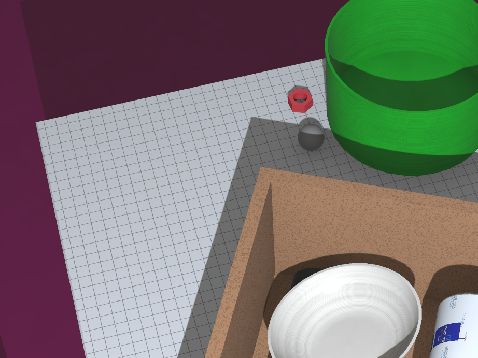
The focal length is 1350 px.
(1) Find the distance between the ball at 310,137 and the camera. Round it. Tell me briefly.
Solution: Roughly 155 centimetres.
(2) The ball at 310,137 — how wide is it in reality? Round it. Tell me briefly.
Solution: Something like 3 centimetres.
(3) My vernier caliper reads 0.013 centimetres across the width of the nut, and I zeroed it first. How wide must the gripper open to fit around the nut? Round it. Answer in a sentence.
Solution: 0.013 centimetres can't be right. It looks like about 3 centimetres.
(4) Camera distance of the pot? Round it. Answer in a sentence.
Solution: The camera is 164 centimetres from the pot.
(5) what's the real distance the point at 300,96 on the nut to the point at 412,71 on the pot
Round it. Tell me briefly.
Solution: About 14 centimetres.
